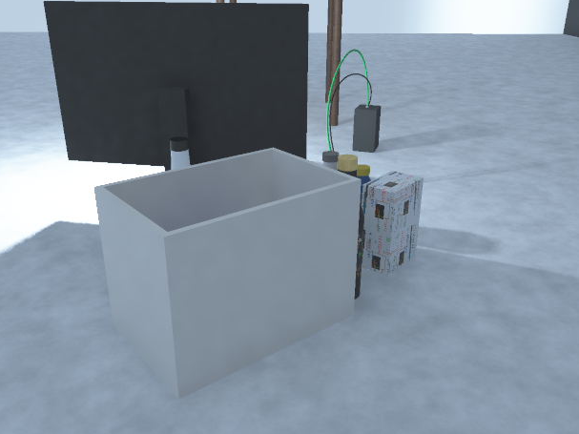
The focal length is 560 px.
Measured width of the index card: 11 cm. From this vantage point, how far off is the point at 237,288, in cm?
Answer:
69.2 cm
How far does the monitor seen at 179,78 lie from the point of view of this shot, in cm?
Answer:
108.1 cm
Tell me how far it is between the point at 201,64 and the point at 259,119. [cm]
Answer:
15 cm
